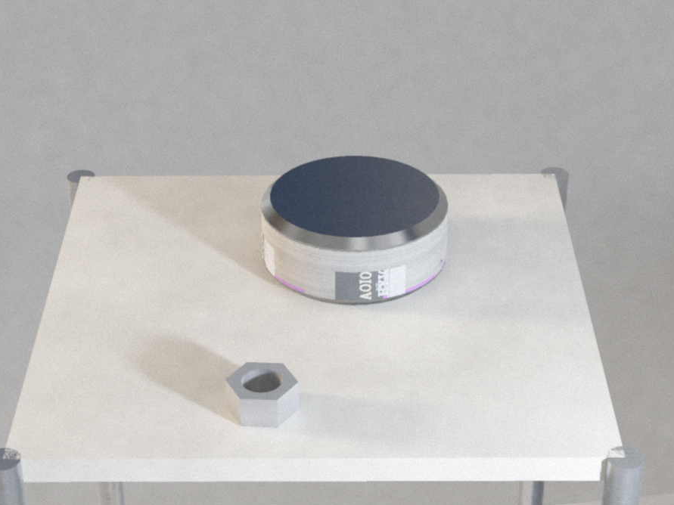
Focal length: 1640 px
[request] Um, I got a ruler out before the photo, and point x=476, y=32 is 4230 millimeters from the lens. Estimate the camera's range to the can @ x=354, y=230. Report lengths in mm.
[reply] 625 millimeters
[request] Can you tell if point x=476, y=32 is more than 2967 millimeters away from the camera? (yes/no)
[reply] yes
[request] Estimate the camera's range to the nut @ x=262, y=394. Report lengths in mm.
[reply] 565 millimeters
